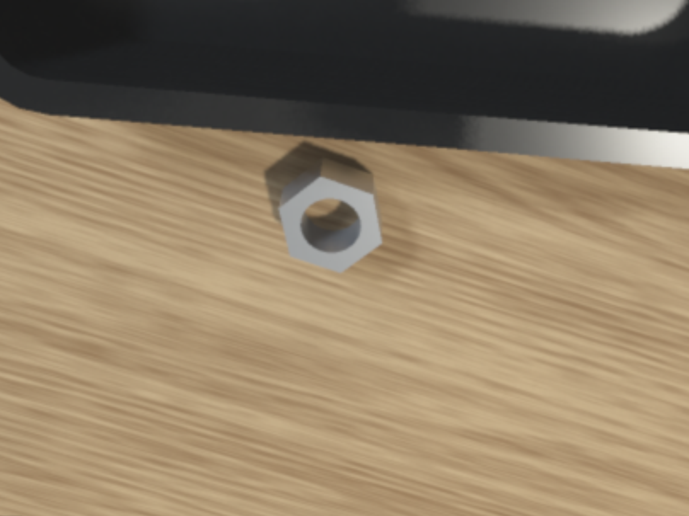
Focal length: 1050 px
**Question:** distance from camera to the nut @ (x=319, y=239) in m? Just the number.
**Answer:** 0.184

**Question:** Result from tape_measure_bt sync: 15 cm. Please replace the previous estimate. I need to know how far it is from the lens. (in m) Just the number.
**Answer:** 0.15

